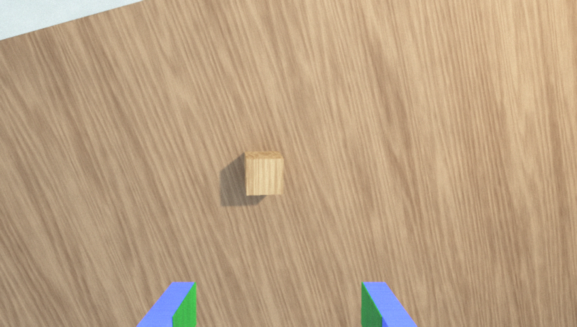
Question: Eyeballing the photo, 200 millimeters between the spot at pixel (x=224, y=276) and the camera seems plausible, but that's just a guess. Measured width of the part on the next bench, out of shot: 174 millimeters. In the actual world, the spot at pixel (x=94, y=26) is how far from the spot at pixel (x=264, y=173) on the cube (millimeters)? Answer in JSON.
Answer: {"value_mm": 211}

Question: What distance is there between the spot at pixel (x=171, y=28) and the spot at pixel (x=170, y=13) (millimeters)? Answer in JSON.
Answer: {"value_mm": 14}

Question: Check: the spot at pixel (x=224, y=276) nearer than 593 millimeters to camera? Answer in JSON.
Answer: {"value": true}

